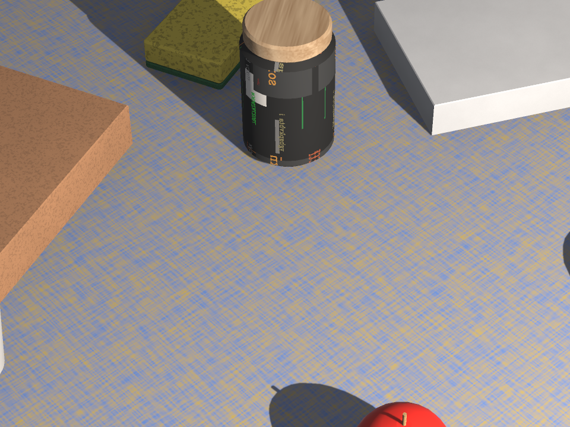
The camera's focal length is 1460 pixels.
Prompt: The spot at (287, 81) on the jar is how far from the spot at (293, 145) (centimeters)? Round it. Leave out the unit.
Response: 6

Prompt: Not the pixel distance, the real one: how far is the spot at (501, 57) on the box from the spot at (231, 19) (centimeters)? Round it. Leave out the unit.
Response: 23

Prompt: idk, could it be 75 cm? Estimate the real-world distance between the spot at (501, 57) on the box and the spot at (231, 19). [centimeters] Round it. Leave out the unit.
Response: 23

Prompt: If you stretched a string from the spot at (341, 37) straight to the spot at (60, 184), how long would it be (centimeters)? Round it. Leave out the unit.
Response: 32

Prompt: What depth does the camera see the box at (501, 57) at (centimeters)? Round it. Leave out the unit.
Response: 120

